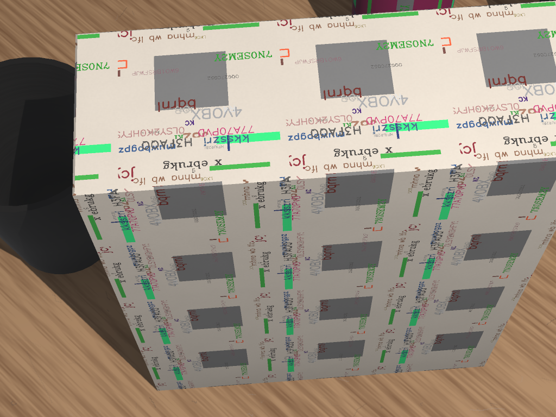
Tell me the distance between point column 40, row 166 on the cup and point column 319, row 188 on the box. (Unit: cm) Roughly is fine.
26
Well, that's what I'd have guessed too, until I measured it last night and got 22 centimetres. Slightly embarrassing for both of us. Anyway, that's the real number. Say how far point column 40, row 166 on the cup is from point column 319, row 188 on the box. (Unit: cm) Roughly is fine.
22
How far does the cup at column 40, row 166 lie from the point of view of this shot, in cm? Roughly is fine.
46
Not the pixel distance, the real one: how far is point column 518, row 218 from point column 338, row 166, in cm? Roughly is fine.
6
